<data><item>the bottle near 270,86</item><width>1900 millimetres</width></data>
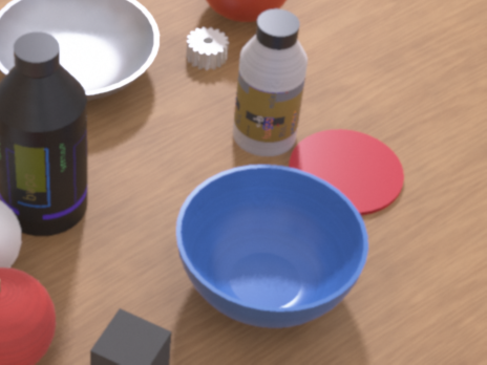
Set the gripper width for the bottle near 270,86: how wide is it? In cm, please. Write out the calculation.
1900 millimetres can't be right, so I'll go by the picture.
Distance ≈ 92.5 cm
Edges: (238, 78), (303, 87)
Span in pixels = √((303 − 238)² + (87 − 78)²) = 66 px
Focal length ≈ 1270 px
Real span = distance × span in pixels ÷ focal length = 92.5 × 66 ÷ 1270 = 4.8 cm
